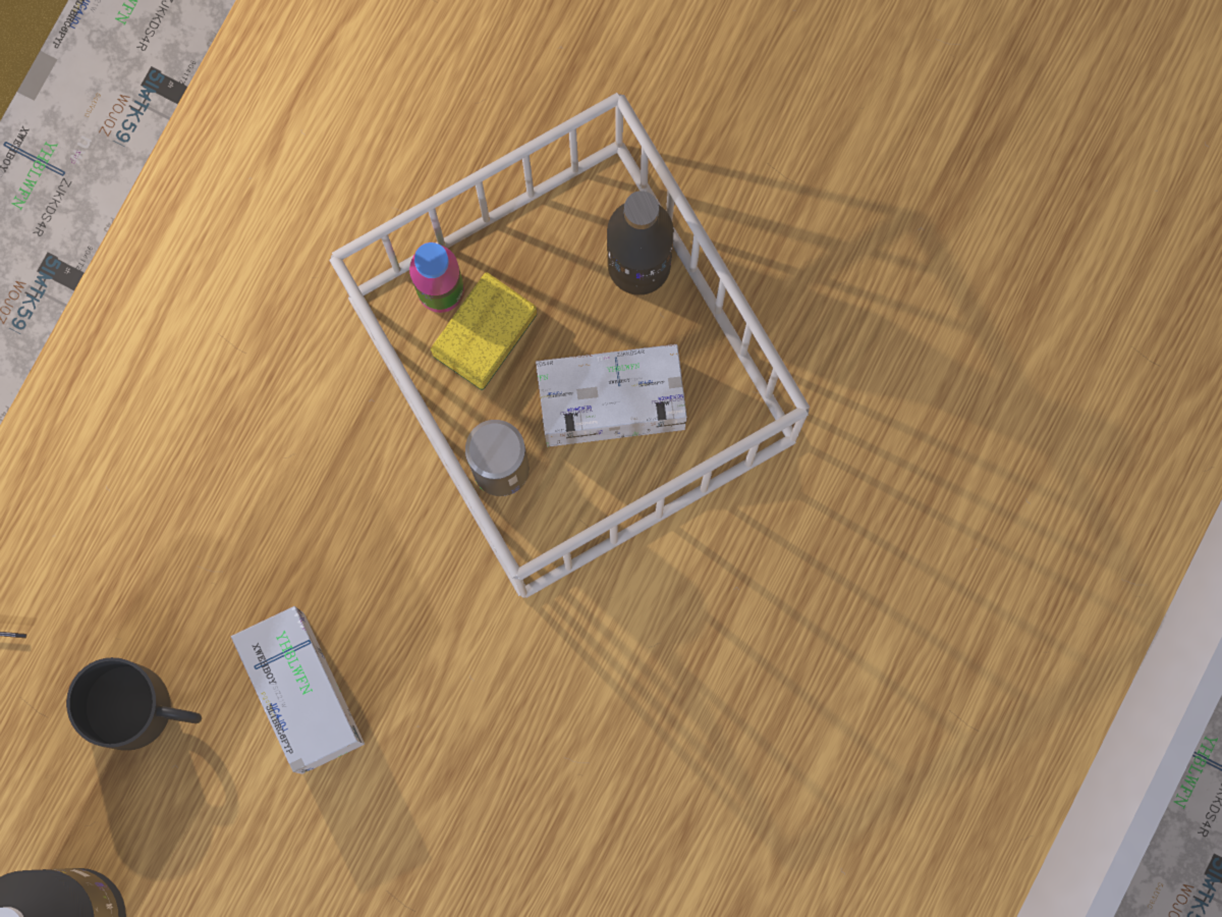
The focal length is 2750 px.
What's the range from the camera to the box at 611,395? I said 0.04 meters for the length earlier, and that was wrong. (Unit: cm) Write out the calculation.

Actual span ≈ 12.9 cm
Edges: (541, 404), (681, 386)
Apparent span = √((681 - 541)² + (404 - 386)²) = 141 px
Depth = focal length · actual span / apparent span = 2750 · 12.9 / 141 = 251.6 cm
